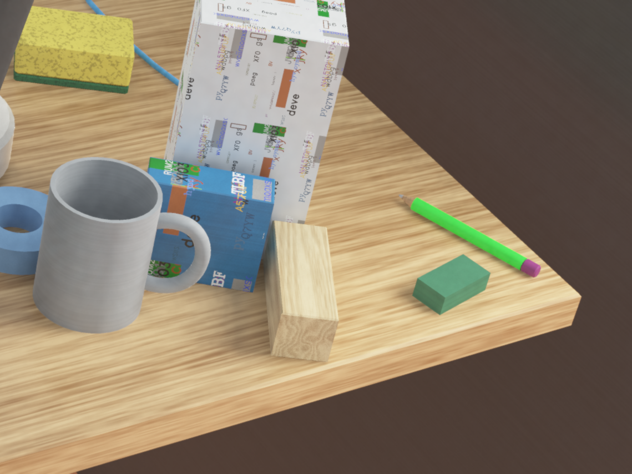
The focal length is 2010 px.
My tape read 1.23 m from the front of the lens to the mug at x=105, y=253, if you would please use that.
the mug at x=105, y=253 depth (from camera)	1.23 m
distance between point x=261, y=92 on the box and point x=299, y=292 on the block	0.13 m
